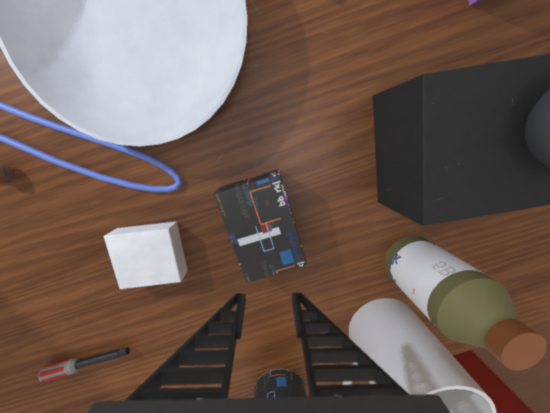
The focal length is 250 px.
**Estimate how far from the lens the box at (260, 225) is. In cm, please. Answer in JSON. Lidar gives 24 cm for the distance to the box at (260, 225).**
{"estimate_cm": 24}

